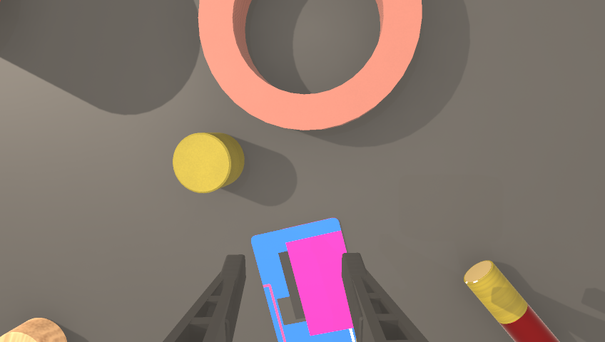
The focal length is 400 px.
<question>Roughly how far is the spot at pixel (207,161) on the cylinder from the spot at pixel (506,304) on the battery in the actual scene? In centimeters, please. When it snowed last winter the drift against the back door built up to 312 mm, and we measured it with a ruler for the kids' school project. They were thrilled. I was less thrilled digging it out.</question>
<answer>17.2</answer>
